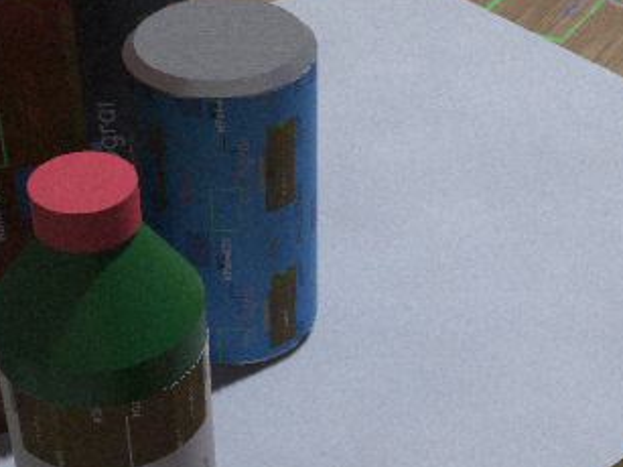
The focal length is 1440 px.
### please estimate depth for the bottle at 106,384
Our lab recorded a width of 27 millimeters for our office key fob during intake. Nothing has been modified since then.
396 millimeters

